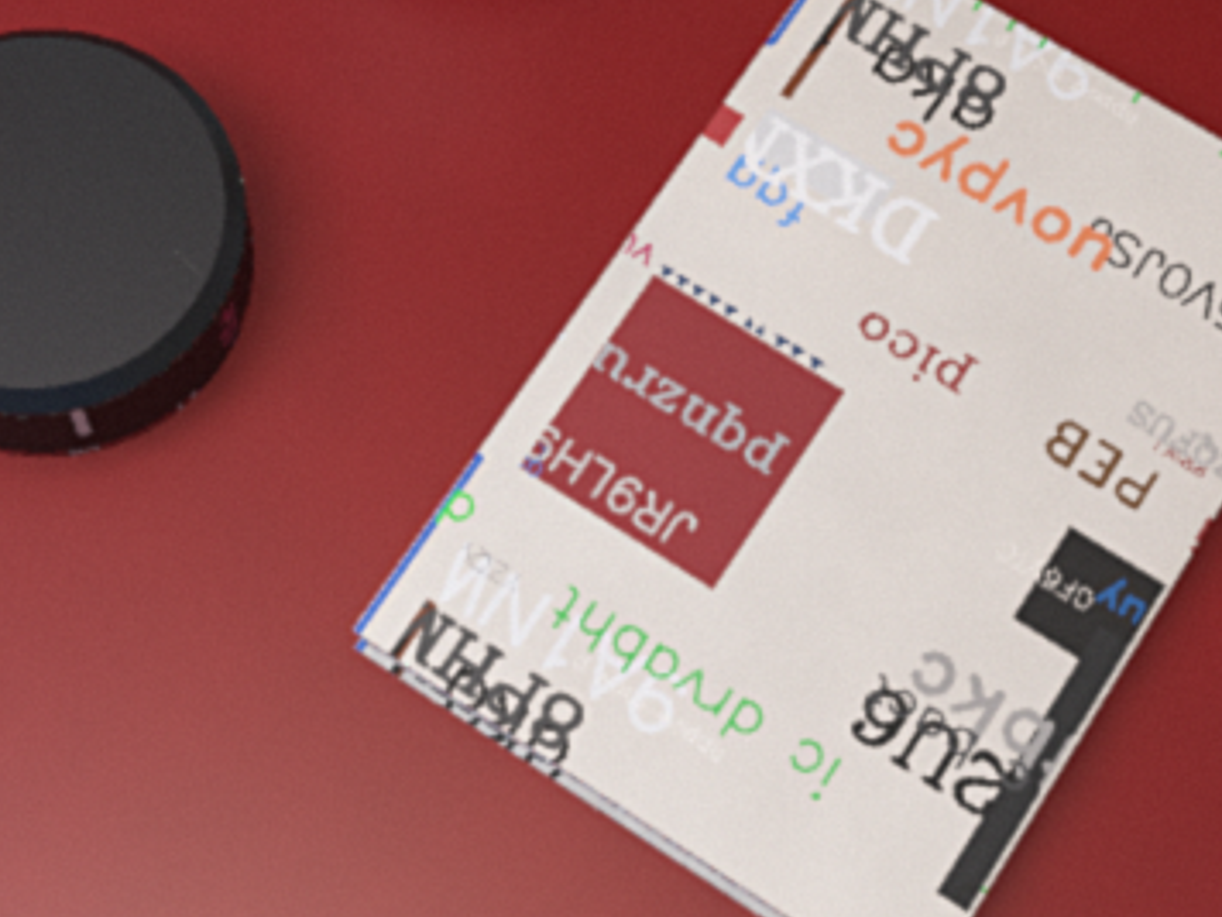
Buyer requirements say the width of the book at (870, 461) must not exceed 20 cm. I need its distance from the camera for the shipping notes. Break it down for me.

Physical size ≈ 12.9 cm
Endpoints: (596, 289), (1147, 624)
Apparent size = √((1147 − 596)² + (624 − 289)²) = 645 px
Focal length ≈ 2670 px
Distance = focal length × physical size / apparent size = 2670 × 12.9 / 645 = 53.4 cm
